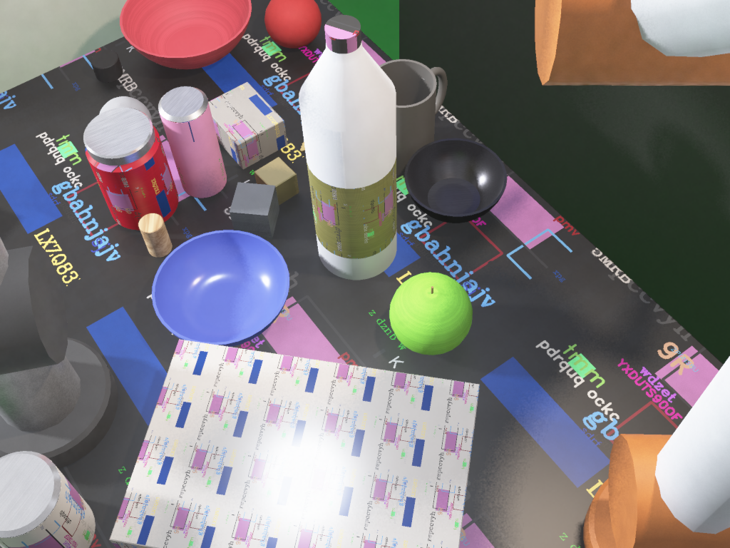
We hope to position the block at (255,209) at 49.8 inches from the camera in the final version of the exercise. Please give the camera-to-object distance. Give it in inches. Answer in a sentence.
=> The range from the camera to the block at (255,209) is 38.4 inches.
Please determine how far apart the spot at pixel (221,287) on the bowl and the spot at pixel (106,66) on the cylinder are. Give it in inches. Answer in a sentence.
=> The 3D distance between the spot at pixel (221,287) on the bowl and the spot at pixel (106,66) on the cylinder comes to 14.7 inches.
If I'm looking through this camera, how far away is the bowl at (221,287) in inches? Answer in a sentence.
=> The bowl at (221,287) has a depth from the camera of 38 inches.
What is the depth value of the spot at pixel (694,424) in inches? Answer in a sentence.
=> The depth of the spot at pixel (694,424) is 22.7 inches.
